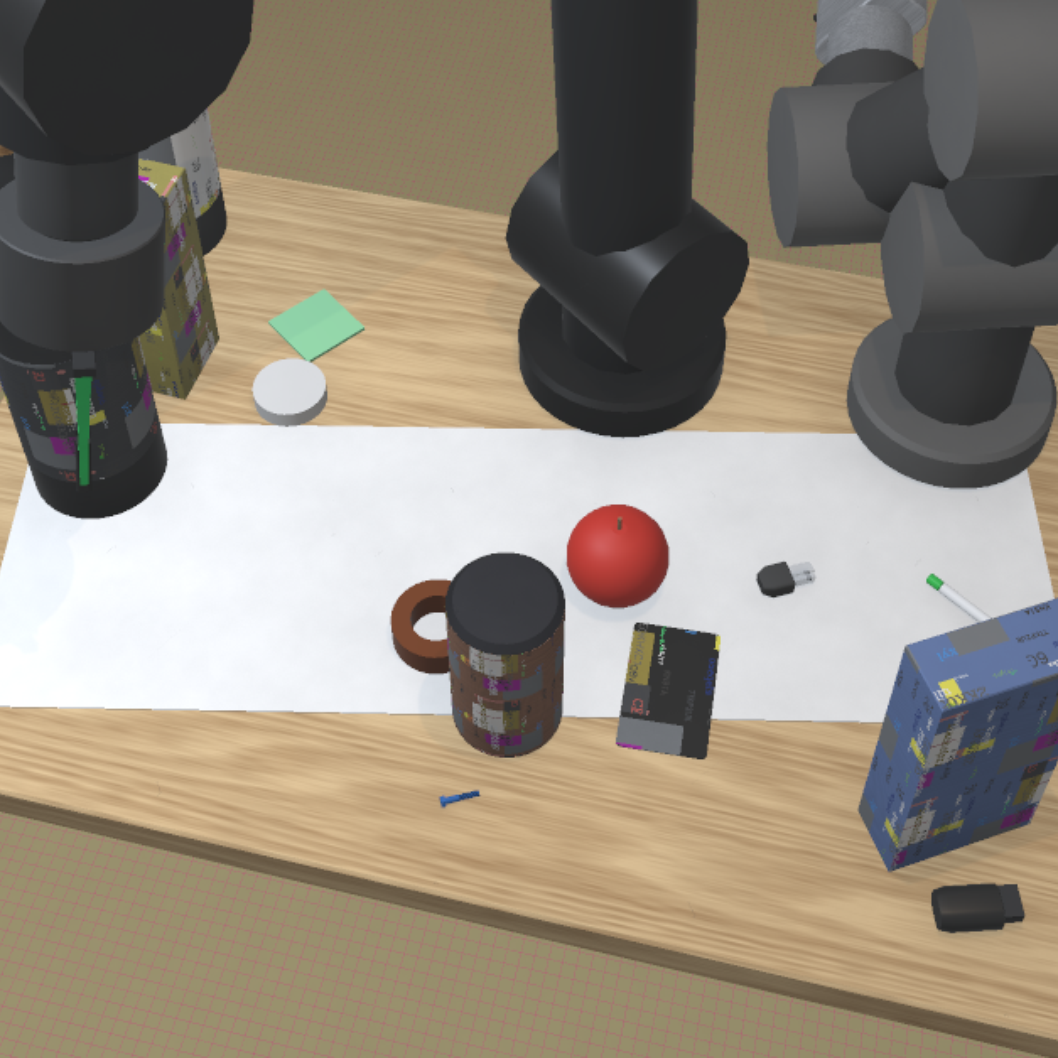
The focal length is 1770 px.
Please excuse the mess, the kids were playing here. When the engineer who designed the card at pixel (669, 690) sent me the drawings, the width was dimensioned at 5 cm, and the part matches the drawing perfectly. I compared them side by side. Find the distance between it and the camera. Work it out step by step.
Physical span ≈ 5.0 cm (your figure)
Edge pixels: (624, 683), (713, 697)
Span in the image = √((713 − 624)² + (697 − 683)²) = 90 px
Distance = focal length × physical span ÷ span in the image = 1770 × 5.0 ÷ 90 = 98.3 cm
